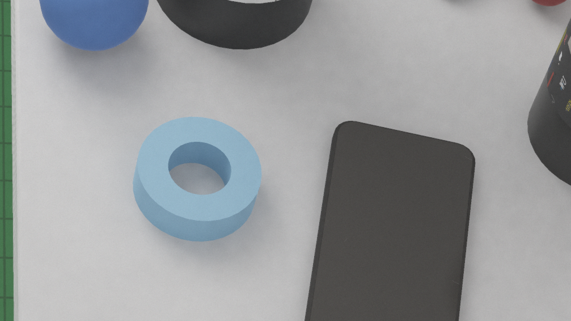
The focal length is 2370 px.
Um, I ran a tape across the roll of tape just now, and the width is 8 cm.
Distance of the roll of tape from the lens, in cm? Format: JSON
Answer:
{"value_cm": 151}
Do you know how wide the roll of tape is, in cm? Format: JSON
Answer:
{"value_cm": 8}
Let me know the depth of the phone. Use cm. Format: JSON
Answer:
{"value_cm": 152}
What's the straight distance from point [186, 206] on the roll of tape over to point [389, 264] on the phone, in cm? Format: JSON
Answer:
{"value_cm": 14}
